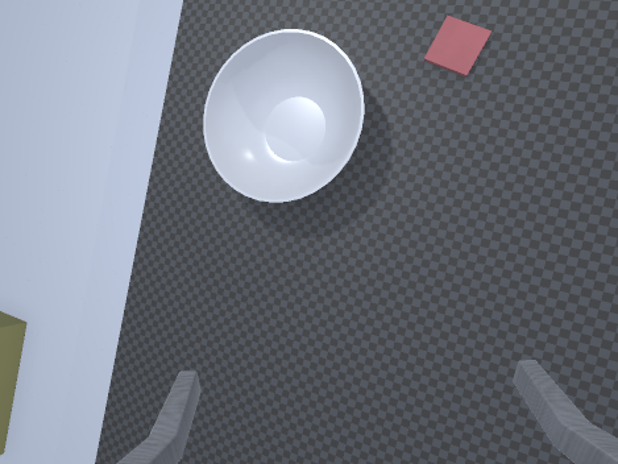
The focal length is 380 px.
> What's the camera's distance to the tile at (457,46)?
Around 38.9 centimetres.
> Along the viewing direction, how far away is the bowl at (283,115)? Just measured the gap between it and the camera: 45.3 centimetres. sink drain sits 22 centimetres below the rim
45.3 centimetres, going by the figure you gave.
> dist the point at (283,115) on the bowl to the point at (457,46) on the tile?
It comes to 19.9 centimetres.
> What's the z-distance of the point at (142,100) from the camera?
139 centimetres.
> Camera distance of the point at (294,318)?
45.1 centimetres.
